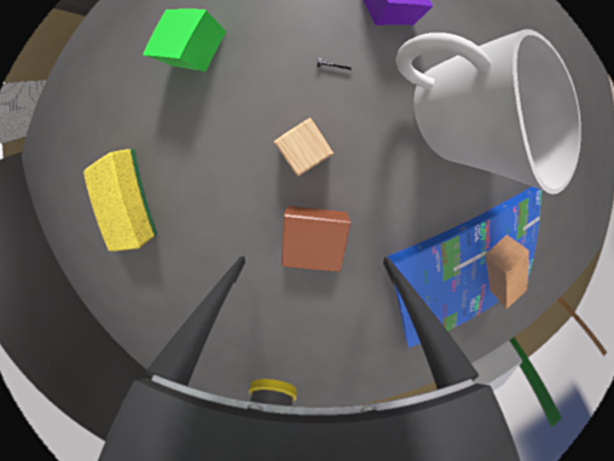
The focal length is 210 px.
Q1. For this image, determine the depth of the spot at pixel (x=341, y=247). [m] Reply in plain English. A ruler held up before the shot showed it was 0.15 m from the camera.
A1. The range from the camera to the spot at pixel (x=341, y=247) is 0.15 m.

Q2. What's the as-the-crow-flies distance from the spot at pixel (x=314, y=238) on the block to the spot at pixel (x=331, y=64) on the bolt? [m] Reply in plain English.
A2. As the crow flies, the spot at pixel (x=314, y=238) on the block to the spot at pixel (x=331, y=64) on the bolt is 0.125 m.

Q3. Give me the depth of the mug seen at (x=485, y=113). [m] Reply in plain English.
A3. The depth of the mug seen at (x=485, y=113) is 0.06 m.

